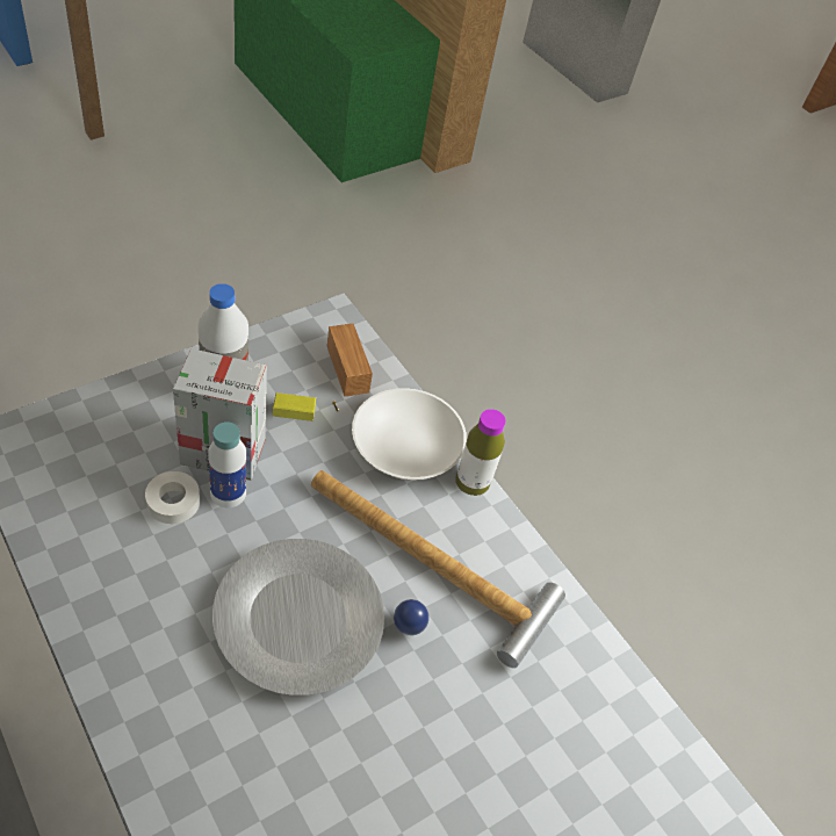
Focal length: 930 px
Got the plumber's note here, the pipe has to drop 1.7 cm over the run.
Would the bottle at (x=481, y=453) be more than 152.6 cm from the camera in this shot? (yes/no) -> No
